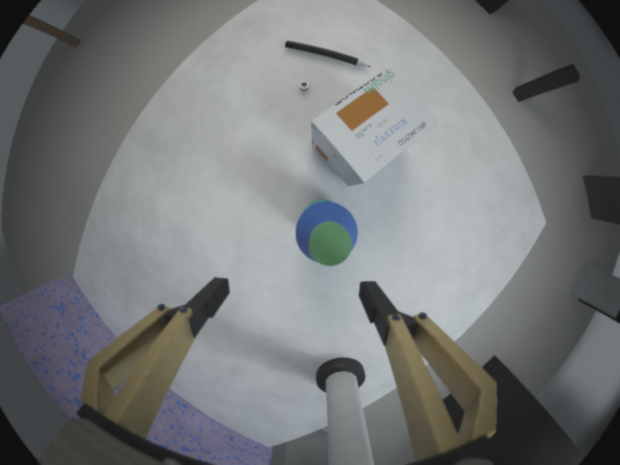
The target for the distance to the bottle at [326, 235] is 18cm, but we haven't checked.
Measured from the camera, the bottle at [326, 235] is 15cm away.
